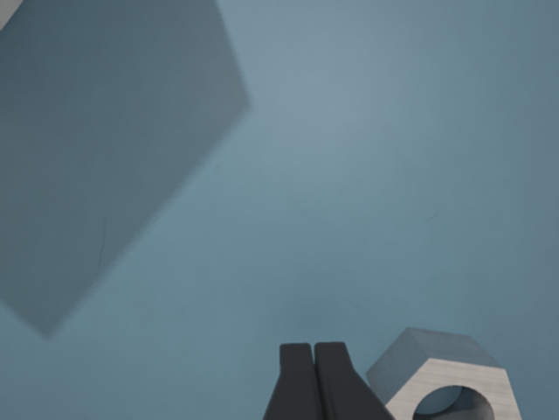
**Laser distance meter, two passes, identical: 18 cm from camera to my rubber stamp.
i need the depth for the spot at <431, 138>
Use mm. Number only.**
120

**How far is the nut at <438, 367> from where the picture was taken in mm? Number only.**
110

